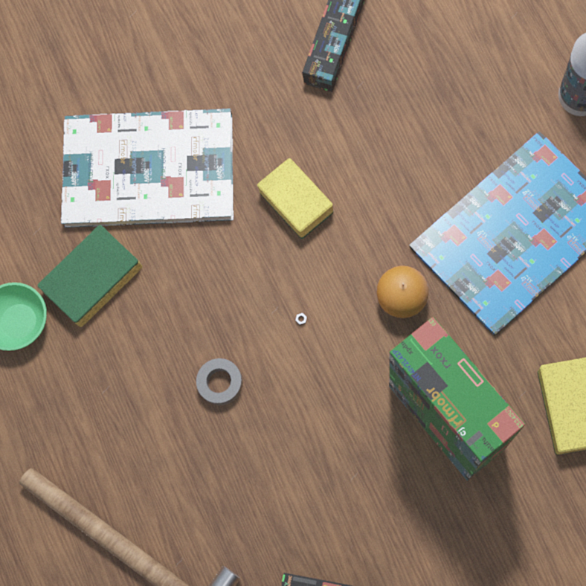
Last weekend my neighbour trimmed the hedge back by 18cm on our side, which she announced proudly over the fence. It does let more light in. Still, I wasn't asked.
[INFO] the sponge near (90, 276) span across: 8cm
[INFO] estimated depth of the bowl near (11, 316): 149cm
